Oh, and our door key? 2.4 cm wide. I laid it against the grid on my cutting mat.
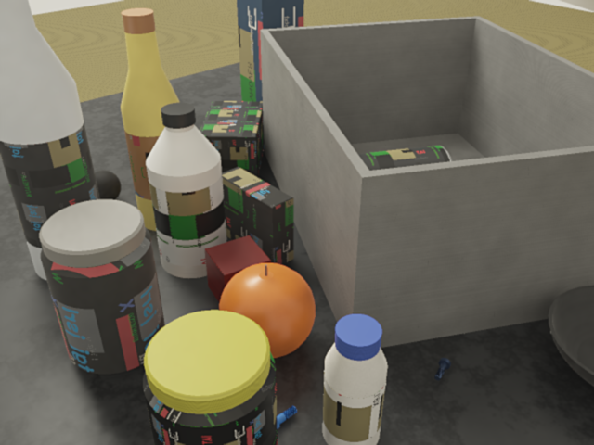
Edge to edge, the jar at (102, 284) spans 7.8 cm.
